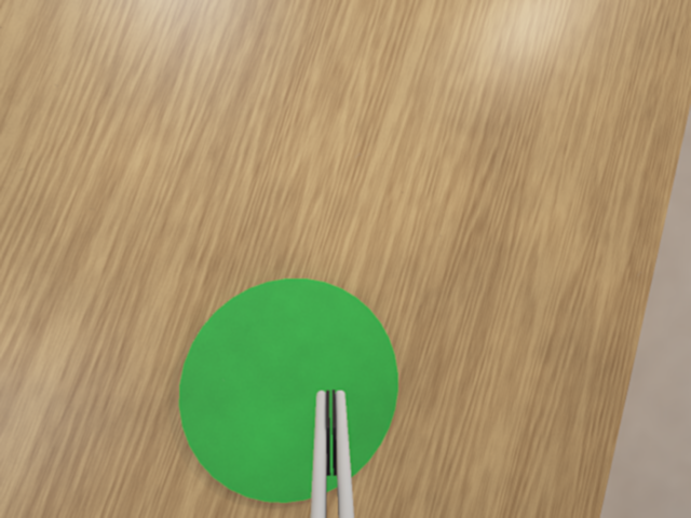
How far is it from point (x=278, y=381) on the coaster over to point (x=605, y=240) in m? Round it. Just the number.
0.21

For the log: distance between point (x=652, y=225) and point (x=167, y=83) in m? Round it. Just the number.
0.29

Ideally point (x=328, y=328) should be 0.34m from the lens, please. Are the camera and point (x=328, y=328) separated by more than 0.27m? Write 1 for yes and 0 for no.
0

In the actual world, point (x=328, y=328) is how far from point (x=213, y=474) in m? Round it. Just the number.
0.08

